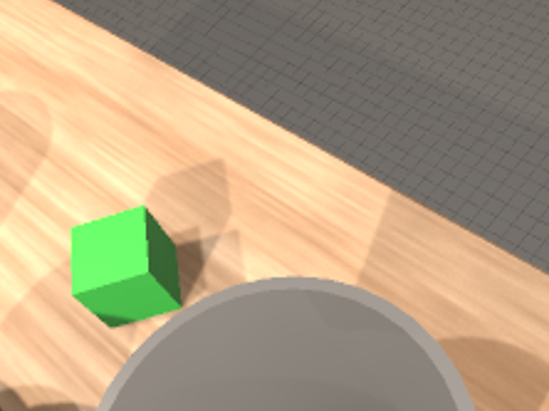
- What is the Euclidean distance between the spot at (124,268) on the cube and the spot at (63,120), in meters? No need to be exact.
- 0.12 m
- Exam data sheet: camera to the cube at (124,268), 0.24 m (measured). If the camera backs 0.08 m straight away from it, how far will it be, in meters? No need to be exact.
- 0.32 m
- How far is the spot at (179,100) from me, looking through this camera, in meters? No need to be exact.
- 0.32 m
